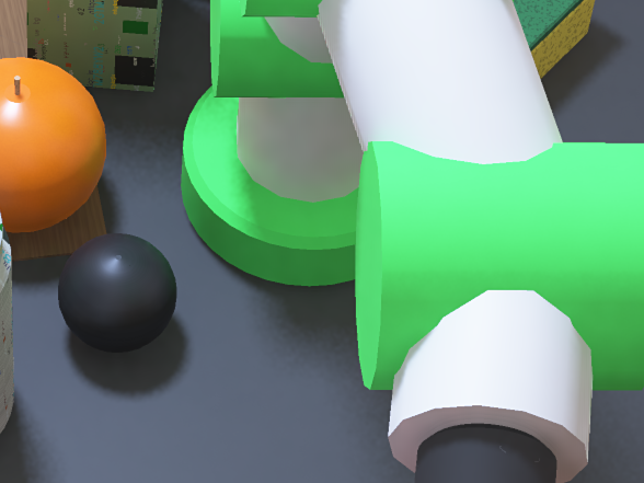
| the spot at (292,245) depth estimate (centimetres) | 121.1 |
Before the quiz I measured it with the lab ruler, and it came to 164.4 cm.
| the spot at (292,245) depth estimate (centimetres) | 164.4 |
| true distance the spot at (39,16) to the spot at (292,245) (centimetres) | 22 |
